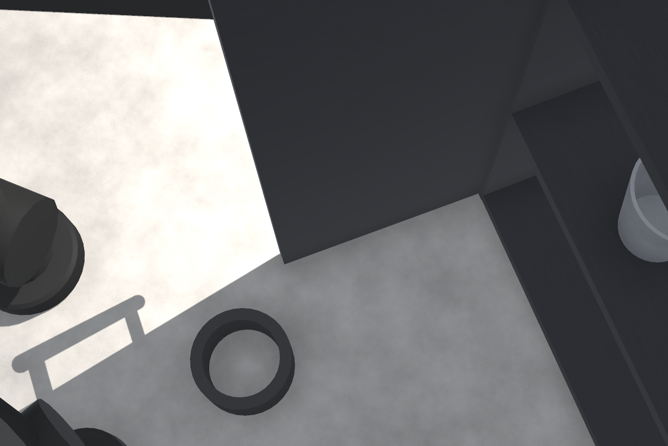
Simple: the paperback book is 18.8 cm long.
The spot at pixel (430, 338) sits 102.8 cm from the camera.
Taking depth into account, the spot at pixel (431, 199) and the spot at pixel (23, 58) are 49.2 cm apart.
